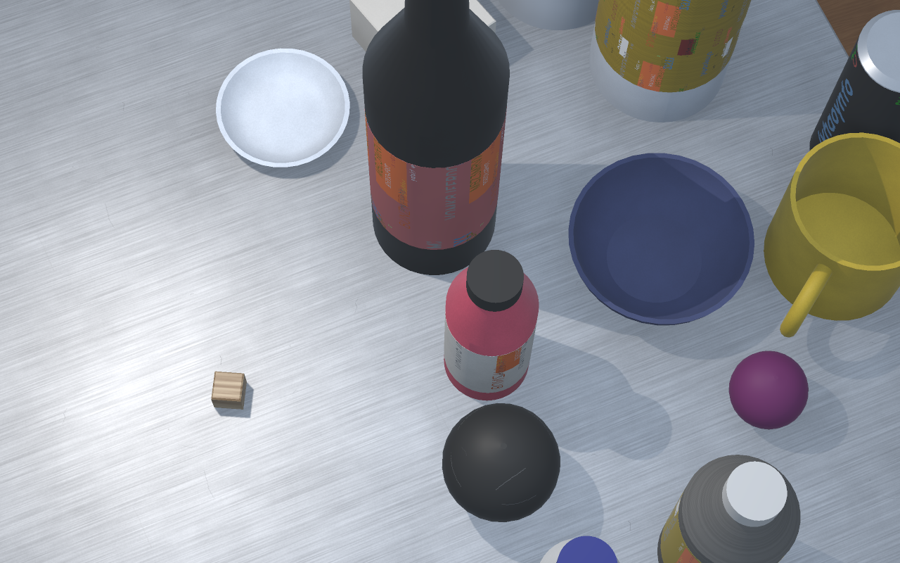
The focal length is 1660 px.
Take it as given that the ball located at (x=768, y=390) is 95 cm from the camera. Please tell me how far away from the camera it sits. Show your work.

Distance from the camera ≈ 95.0 cm (from the question)
Answer: 95.0 cm
